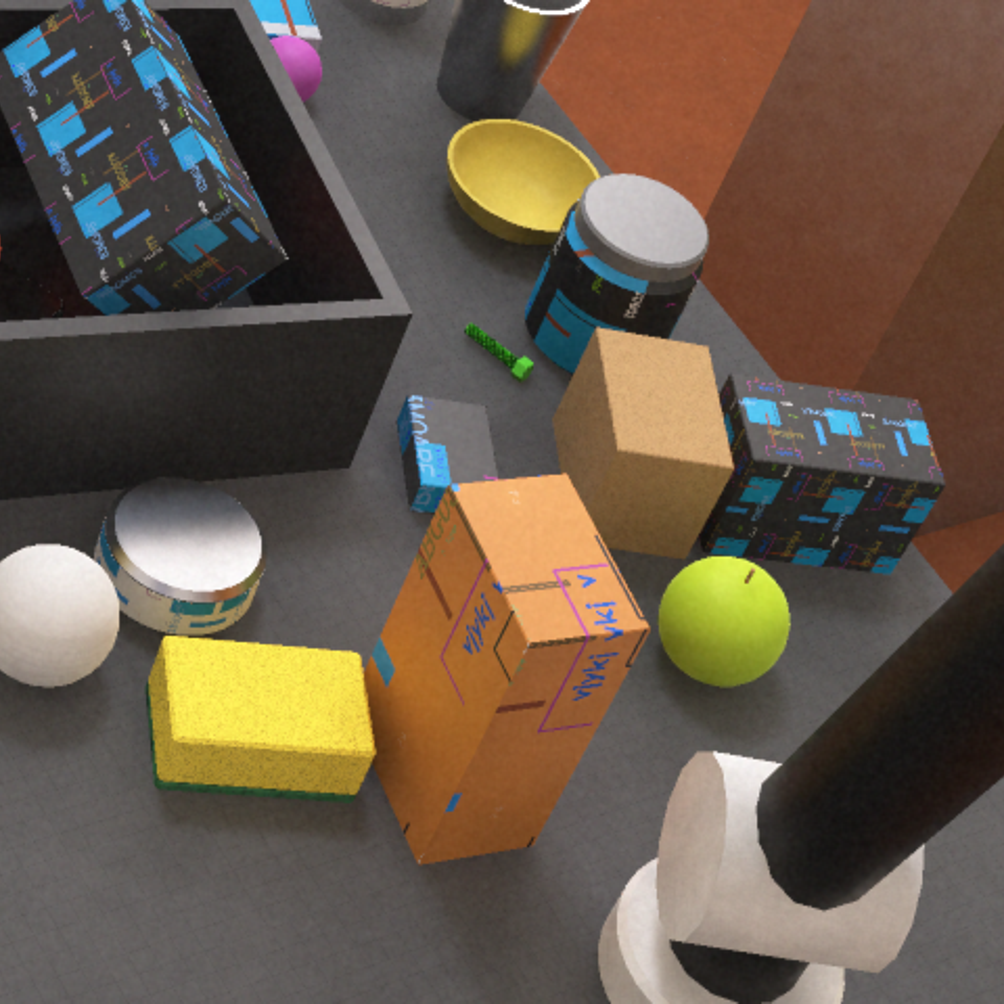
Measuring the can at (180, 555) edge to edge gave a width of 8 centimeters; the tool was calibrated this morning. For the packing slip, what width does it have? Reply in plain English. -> Using the given value, 8 centimeters.
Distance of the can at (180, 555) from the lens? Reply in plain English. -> That's 143 centimeters.
